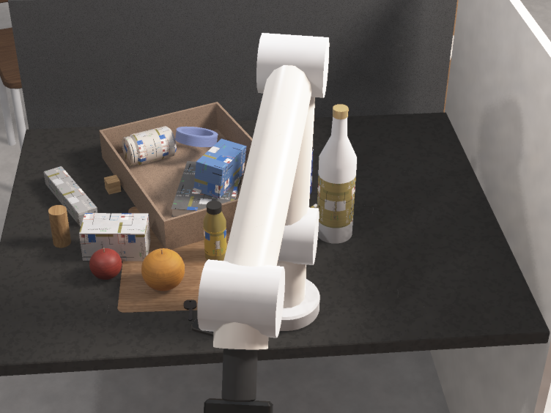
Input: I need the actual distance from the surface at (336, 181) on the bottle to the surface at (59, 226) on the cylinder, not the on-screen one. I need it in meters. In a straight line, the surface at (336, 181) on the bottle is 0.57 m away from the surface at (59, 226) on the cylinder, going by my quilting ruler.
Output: 0.57 m.
